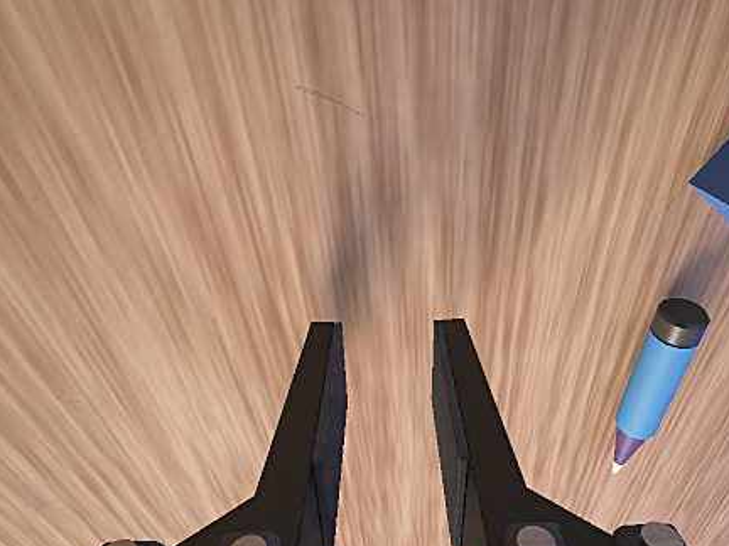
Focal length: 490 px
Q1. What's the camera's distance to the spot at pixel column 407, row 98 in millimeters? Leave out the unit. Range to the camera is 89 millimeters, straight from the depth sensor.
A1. 89

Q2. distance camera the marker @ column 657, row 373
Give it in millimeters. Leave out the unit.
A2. 143

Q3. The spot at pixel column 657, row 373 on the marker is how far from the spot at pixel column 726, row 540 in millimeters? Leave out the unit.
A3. 287

